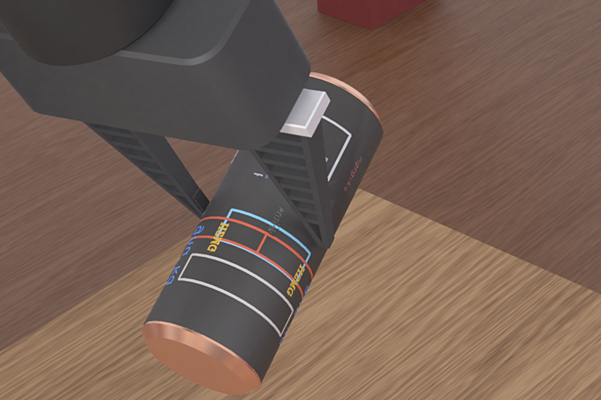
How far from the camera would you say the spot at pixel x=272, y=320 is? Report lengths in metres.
0.568 m

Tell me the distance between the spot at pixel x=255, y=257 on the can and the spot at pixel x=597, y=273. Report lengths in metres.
1.987 m

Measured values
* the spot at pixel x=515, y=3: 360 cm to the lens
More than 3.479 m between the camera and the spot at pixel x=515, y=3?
yes

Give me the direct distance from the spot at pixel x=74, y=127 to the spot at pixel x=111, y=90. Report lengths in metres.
2.683 m

